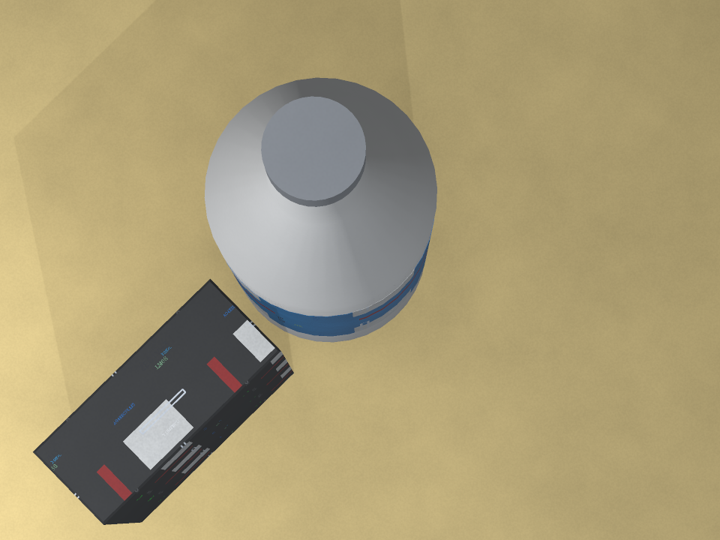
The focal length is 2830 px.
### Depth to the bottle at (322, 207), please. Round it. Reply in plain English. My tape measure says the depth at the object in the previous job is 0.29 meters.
Seen from the camera, the bottle at (322, 207) lies at a depth of 0.83 meters.

